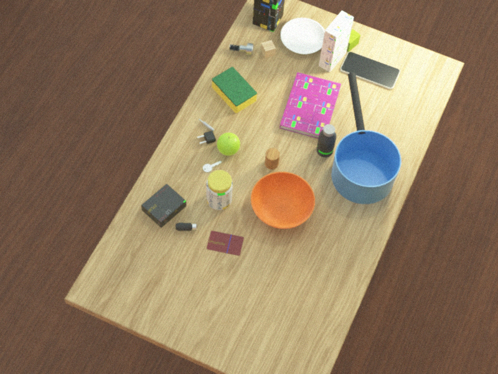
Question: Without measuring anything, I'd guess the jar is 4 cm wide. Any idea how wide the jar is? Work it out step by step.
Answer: Distance from the camera ≈ 229.1 cm
Edge pixels: (206, 190), (231, 190)
Size in pixels = 231 - 206 = 25 px
Focal length ≈ 920 px
Real size = distance from the camera × size in pixels / focal length = 229.1 × 25 / 920 = 6.2 cm
